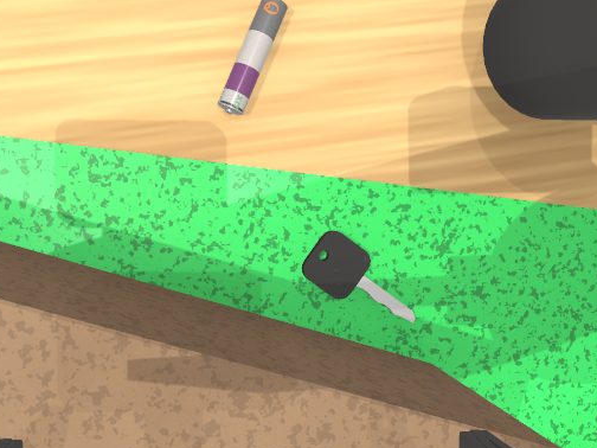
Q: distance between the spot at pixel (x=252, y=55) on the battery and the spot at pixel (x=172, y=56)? About 1.2 in
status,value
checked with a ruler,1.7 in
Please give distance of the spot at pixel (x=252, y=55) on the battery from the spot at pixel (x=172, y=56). 1.7 in
